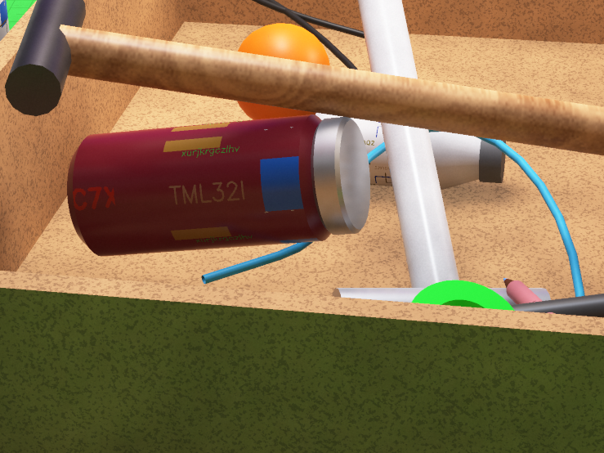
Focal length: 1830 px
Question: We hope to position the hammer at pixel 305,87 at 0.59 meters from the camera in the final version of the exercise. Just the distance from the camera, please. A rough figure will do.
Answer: Looks like 0.92 meters.

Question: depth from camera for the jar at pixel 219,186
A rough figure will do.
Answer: Depth: 0.92 meters.

